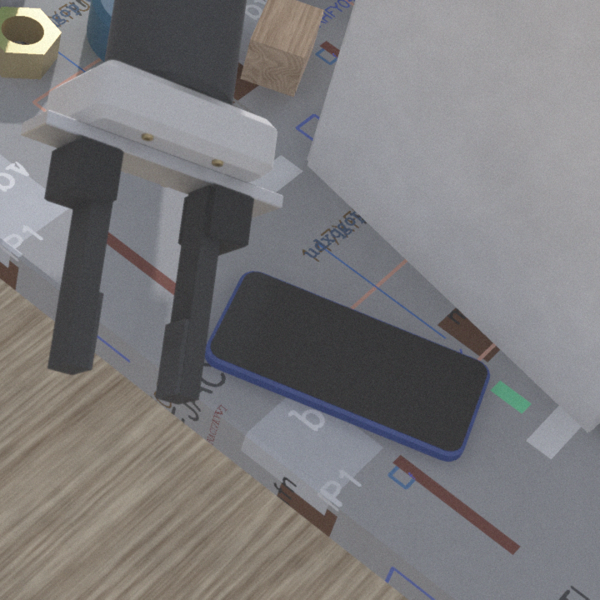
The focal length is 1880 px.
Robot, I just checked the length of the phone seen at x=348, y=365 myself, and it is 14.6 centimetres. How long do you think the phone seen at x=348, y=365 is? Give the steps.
Actual span = 14.6 cm (as stated)
Answer: 14.6 cm
